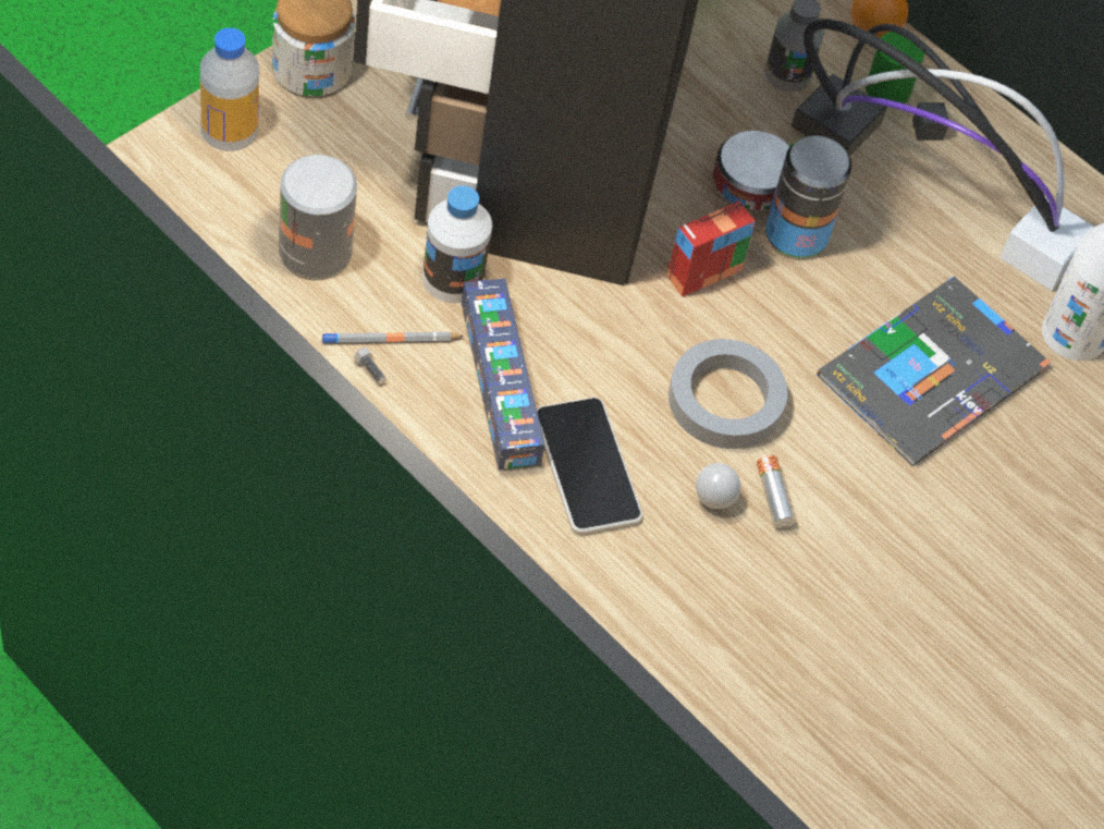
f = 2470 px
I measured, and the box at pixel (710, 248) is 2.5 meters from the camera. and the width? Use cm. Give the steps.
Depth = 250.0 cm, as given
Opposite edges: (668, 267), (751, 230)
Size in the image = sqrt((751 - 668)^2 + (267 - 230)^2) = 91 px
Actual size = depth * size in the image / focal length = 250.0 * 91 / 2470 = 9.2 cm
